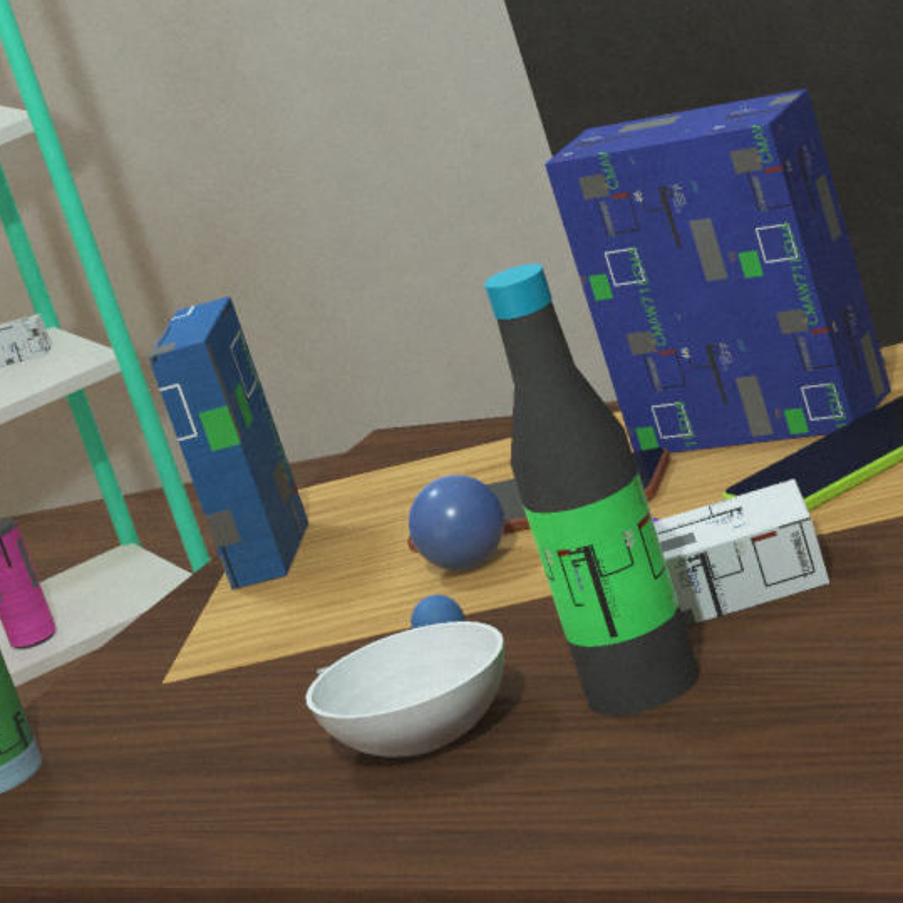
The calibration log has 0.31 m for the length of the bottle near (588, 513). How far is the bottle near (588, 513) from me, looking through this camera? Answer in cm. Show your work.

True span ≈ 31.0 cm (as stated)
Edges: (511, 268), (649, 707)
Span in pixels = √((649 − 511)² + (707 − 268)²) = 460 px
Focal length ≈ 3340 px
Depth = focal length × true span / span in pixels = 3340 × 31.0 / 460 = 225.1 cm
